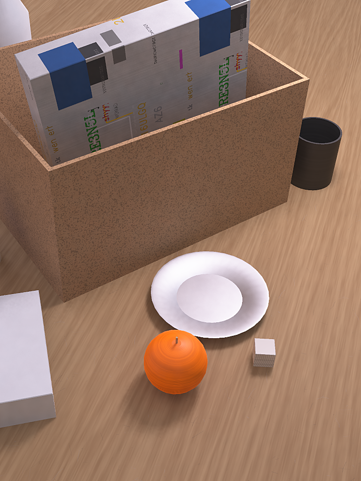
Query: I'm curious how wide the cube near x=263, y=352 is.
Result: 2.8 centimeters.
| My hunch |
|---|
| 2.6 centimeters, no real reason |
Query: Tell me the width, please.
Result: 2.8 centimeters.
